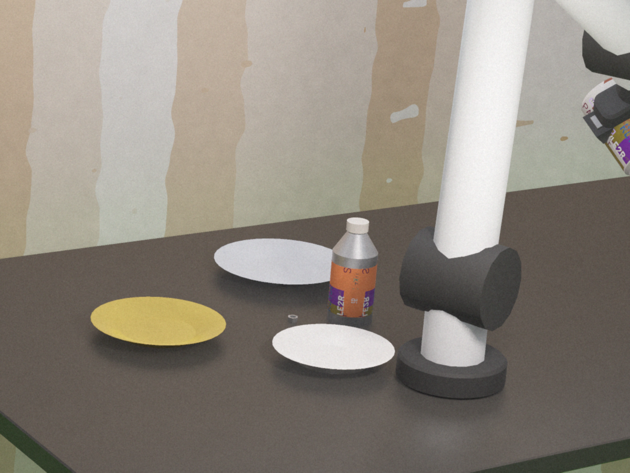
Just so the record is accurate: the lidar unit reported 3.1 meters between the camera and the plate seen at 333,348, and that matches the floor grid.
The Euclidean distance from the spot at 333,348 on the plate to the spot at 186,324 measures 0.2 meters.
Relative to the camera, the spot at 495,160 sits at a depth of 2.9 meters.
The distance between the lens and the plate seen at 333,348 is 3.1 meters.
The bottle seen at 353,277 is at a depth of 3.2 meters.
